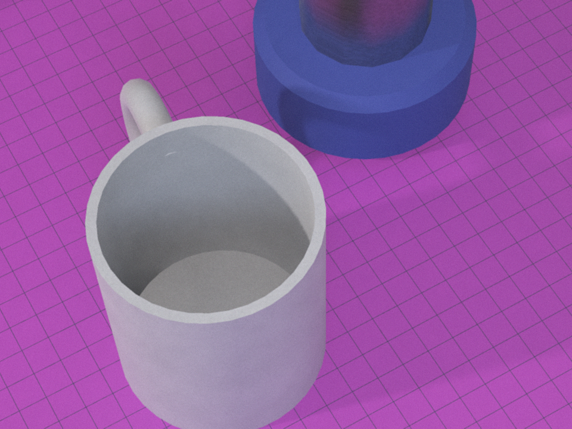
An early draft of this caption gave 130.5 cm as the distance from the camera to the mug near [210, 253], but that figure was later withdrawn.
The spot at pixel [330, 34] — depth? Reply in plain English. Its depth is about 47 cm.
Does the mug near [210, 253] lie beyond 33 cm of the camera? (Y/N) Y
